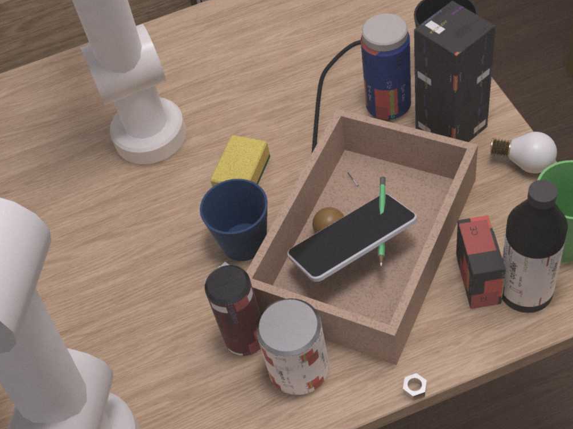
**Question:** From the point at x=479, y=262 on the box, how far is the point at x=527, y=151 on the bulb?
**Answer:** It's about 211mm.

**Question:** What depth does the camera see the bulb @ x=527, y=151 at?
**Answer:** Somewhere near 1190mm.

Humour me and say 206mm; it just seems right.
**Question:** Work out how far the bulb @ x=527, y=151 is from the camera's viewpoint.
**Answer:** Around 1190mm.

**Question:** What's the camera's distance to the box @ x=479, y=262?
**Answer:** I'd say 1061mm.

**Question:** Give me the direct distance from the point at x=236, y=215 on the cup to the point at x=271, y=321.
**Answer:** Approximately 243mm.

